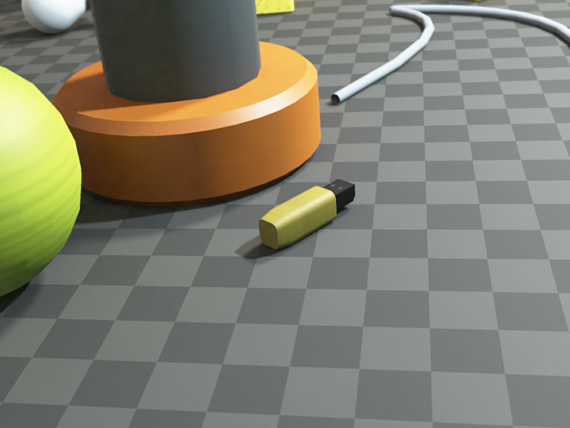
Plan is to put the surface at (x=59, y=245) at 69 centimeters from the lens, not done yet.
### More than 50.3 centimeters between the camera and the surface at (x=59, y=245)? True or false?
false

